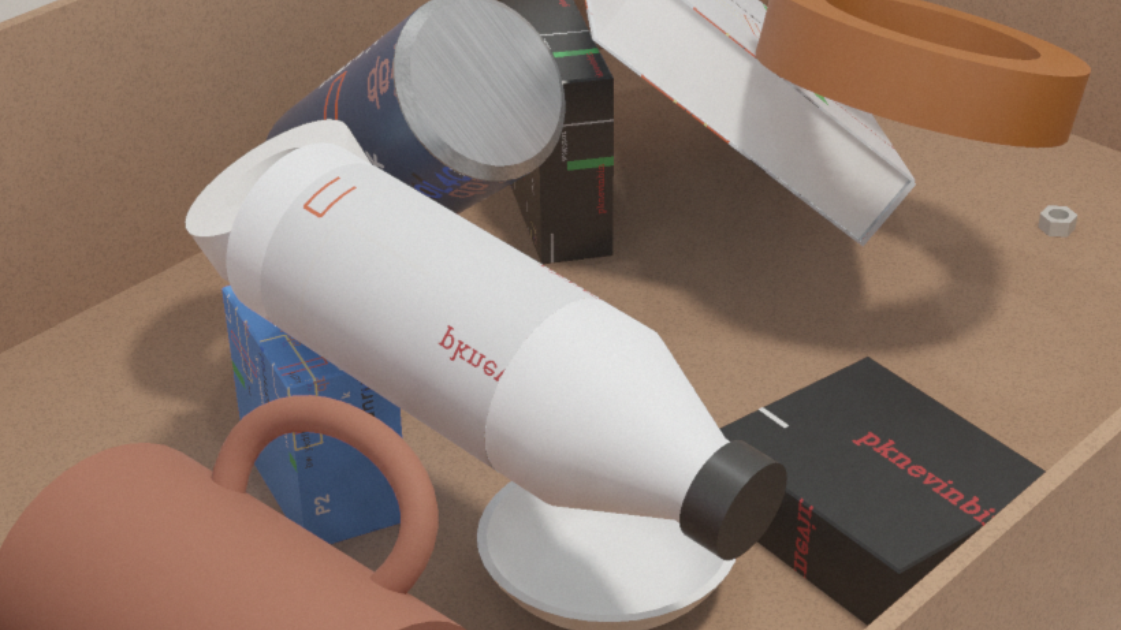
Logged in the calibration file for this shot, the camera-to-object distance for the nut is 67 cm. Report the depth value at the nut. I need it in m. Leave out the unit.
0.67
